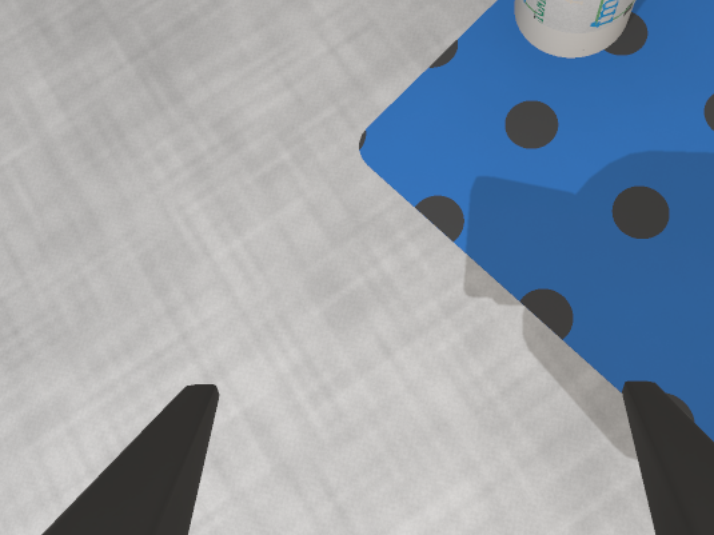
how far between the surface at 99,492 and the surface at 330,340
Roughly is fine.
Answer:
12 cm
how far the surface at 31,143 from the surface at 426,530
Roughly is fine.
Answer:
20 cm
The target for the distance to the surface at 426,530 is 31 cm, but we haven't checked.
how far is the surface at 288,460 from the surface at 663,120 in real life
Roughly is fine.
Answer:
17 cm
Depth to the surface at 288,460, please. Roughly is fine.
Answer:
20 cm
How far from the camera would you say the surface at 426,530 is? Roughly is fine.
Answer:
19 cm
